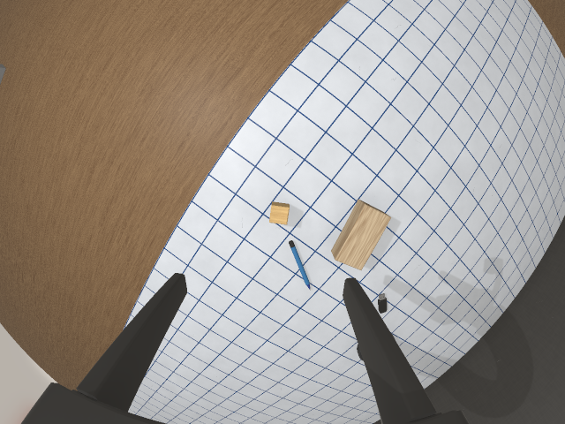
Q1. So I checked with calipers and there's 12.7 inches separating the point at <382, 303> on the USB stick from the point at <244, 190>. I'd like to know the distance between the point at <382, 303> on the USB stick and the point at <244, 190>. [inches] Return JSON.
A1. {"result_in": 12.7}

